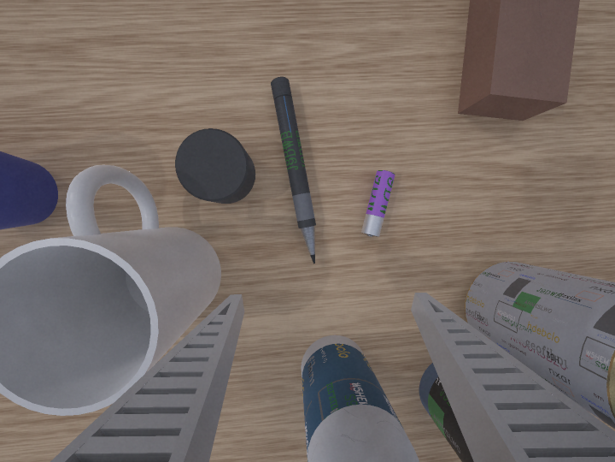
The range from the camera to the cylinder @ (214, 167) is 17.2 centimetres.
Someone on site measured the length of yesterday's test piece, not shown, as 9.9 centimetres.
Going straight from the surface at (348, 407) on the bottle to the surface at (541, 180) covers 23.7 centimetres.
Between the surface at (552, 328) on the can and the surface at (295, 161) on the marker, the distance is 18.7 centimetres.
